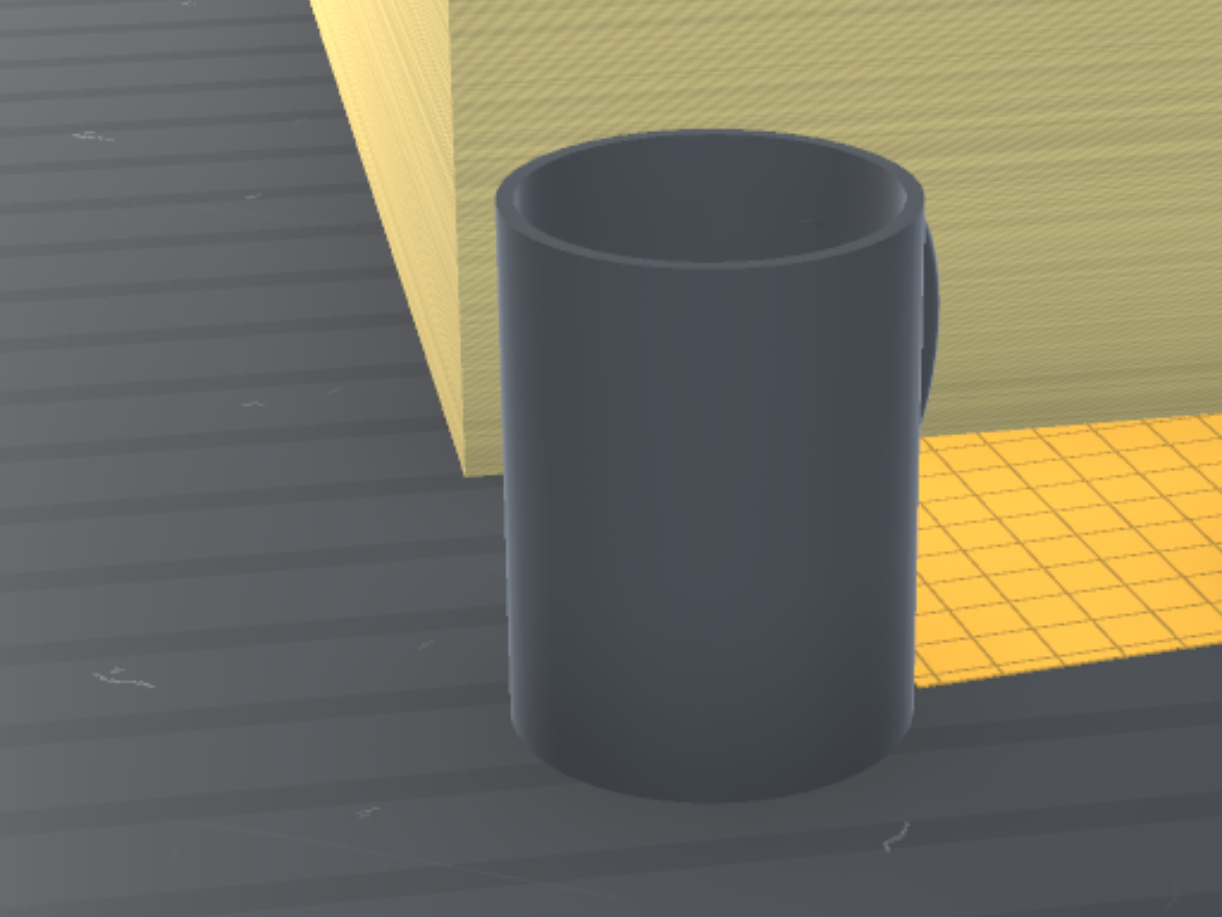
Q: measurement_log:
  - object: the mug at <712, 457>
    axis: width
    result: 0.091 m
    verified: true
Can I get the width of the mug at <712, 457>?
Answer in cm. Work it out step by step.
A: Actual span = 9.1 cm, as given
There's nothing to calculate: the width is 9.1 cm.
